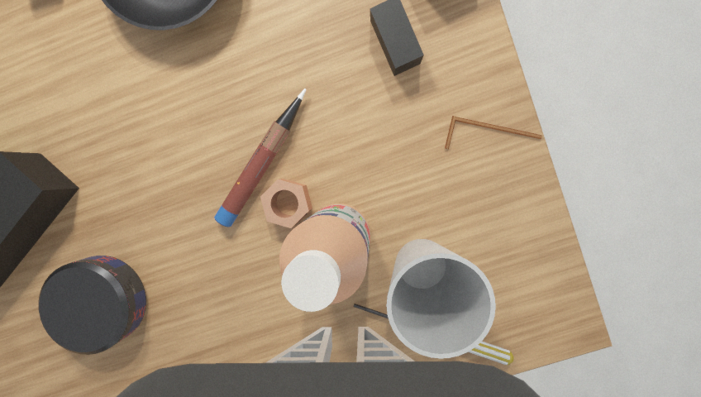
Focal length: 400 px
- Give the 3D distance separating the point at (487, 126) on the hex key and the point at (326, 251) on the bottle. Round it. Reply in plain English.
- Estimated: 20 centimeters.
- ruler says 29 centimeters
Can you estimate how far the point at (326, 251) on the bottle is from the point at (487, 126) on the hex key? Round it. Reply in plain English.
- Straight line: 29 centimeters.
